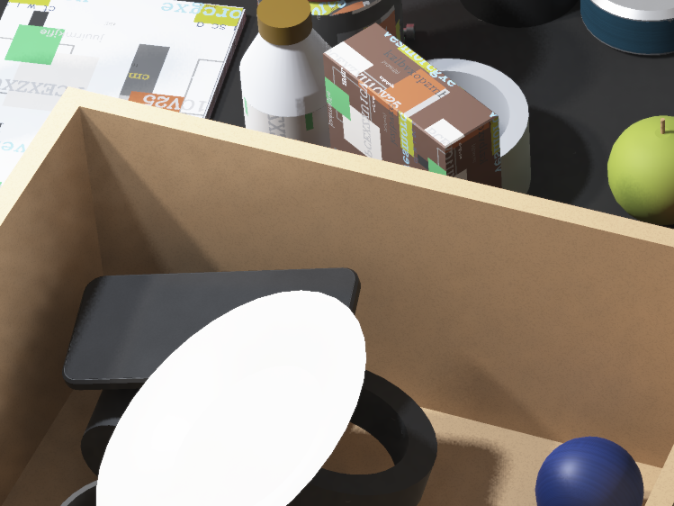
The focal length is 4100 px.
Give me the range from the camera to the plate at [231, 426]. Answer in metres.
Roughly 2.08 m.
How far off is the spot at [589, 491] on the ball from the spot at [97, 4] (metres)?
Approximately 0.53 m.
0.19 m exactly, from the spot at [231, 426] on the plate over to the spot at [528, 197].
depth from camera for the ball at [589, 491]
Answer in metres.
That's 2.09 m.
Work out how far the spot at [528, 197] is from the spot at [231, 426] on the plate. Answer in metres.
It comes to 0.19 m.
